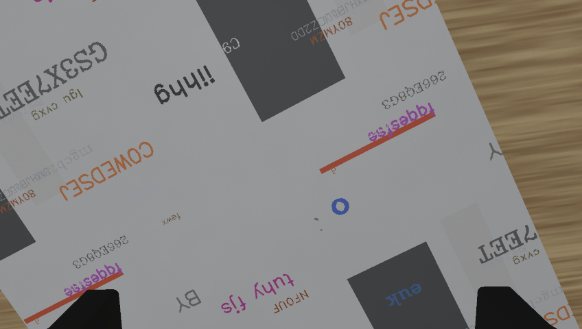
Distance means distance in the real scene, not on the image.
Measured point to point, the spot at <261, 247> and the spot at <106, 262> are 6.5 centimetres apart.
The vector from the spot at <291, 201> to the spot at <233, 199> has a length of 2.3 centimetres.
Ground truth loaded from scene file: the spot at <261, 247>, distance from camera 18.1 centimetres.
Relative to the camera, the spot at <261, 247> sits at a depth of 18.1 centimetres.
